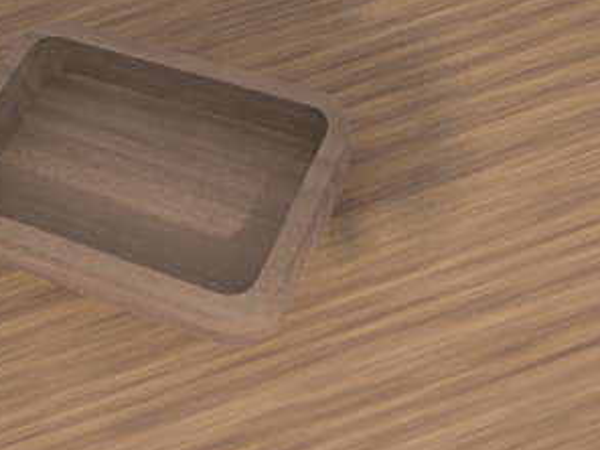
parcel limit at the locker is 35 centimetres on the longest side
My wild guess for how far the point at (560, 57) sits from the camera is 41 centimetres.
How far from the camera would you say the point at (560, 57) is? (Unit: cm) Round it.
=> ~23 centimetres
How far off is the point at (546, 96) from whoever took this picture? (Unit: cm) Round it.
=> ~22 centimetres
